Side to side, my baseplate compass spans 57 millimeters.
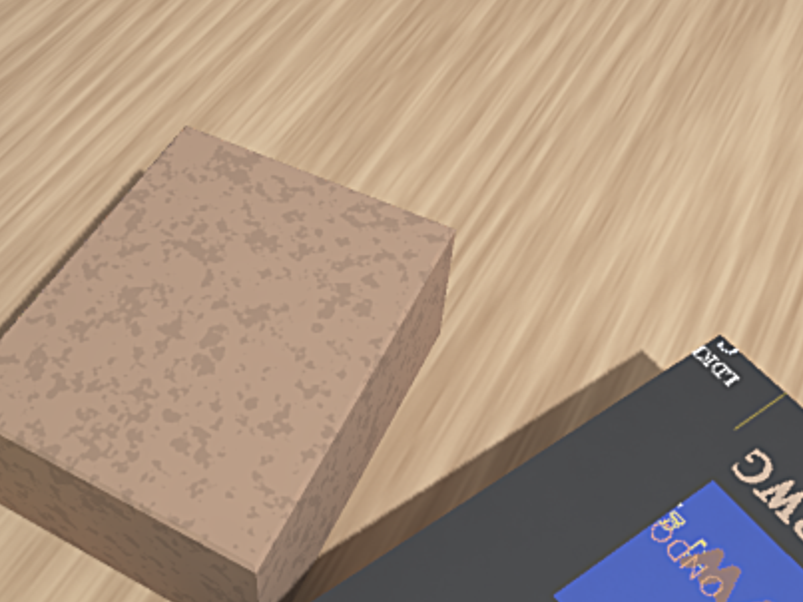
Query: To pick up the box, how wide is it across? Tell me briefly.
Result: The physical width of the box comes out to 73 millimeters.
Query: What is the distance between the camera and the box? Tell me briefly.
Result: The distance from the camera to the box is 197 millimeters.
